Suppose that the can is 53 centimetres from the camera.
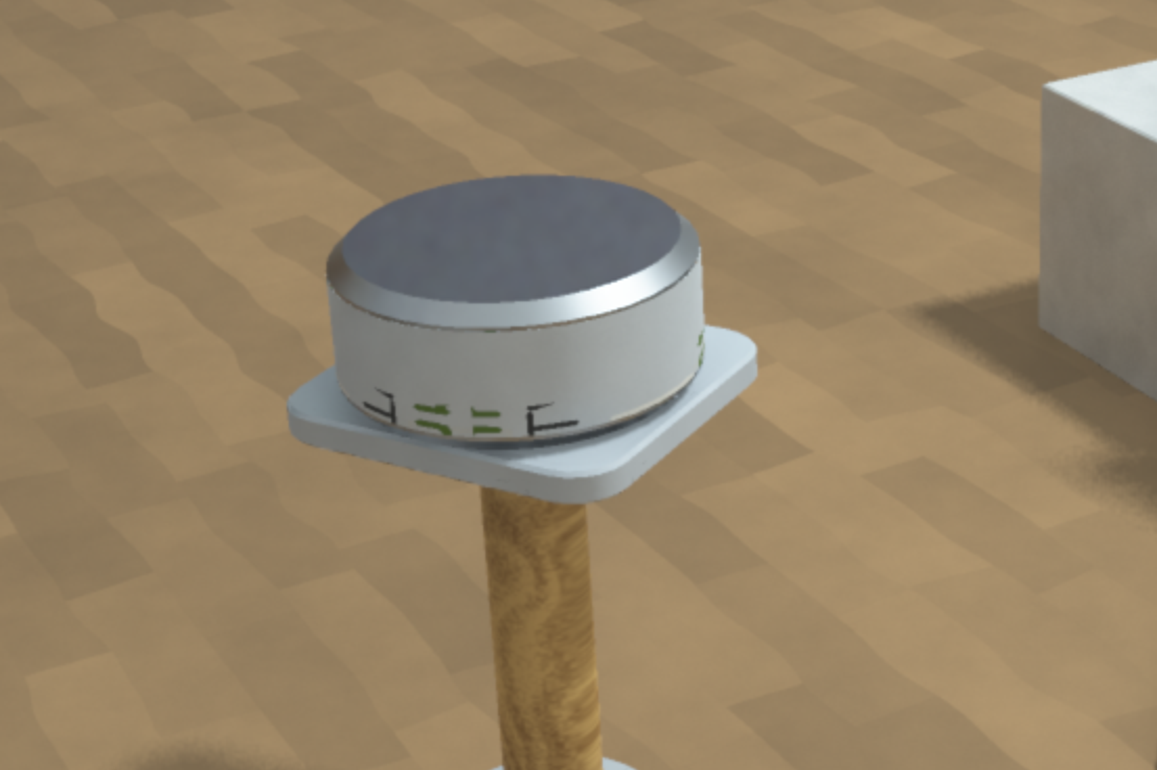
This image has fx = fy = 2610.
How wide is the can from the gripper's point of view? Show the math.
Distance from the camera ≈ 53.0 cm (your figure)
Endpoints: (330, 320), (702, 304)
Apparent span = sqrt((702 - 330)^2 + (320 - 304)^2) = 372 px
Actual span = distance from the camera * apparent span / focal length = 53.0 * 372 / 2610 = 7.6 cm
